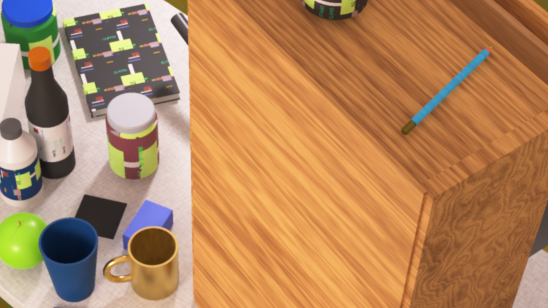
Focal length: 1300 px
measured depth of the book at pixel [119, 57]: 2029 mm
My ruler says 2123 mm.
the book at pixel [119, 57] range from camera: 2123 mm
